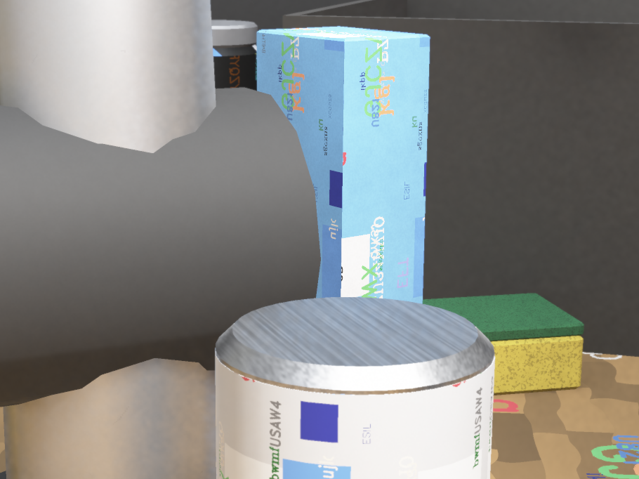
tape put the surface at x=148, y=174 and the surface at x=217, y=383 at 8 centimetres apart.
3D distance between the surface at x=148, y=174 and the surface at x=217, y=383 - 8 centimetres.
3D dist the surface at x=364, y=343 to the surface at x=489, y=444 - 4 centimetres.
